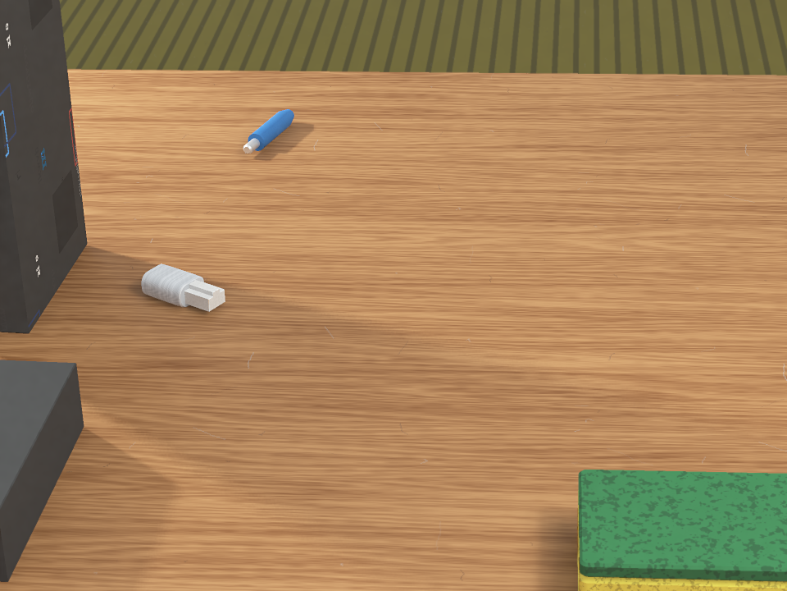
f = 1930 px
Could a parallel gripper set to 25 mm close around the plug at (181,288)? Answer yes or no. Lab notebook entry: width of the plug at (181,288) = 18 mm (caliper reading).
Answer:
Yes
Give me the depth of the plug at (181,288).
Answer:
923 mm
